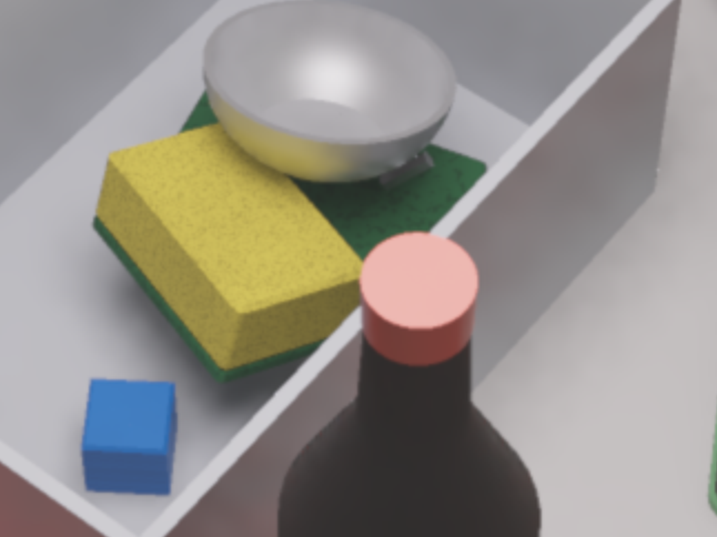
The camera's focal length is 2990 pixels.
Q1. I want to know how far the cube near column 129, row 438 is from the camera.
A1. 1060 mm

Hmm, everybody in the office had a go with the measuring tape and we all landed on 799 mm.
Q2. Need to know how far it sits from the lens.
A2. 799 mm

